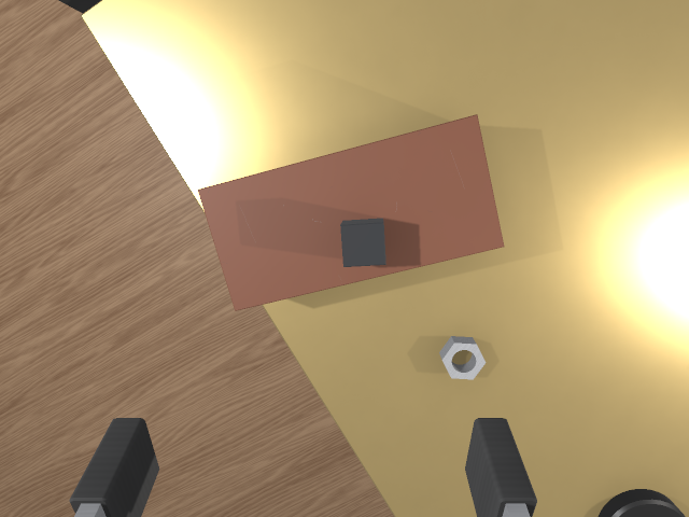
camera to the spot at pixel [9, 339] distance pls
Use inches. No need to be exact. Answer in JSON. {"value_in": 51}
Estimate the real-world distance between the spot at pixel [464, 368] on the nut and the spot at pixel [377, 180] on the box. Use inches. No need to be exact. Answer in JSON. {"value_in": 9}
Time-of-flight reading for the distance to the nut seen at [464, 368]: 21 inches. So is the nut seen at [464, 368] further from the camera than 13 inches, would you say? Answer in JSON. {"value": true}
